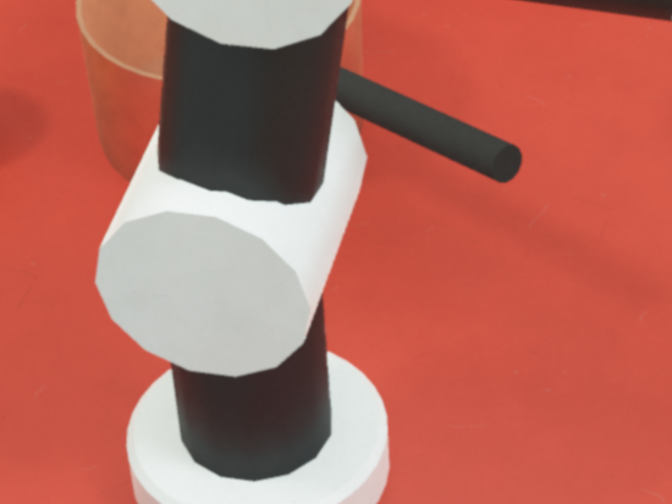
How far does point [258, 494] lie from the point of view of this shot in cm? 122.5 cm
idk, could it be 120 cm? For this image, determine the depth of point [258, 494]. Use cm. 122.5 cm
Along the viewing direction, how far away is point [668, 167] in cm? 145.3 cm
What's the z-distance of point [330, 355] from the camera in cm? 129.7 cm
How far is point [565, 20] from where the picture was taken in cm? 157 cm
